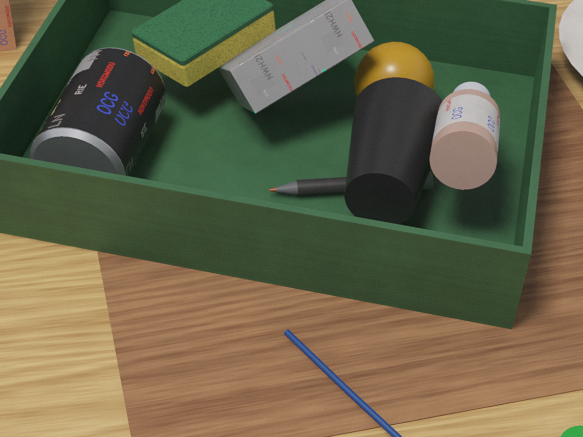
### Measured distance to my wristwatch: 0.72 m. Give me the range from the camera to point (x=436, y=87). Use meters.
1.009

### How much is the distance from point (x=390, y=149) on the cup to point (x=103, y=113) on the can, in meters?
0.211

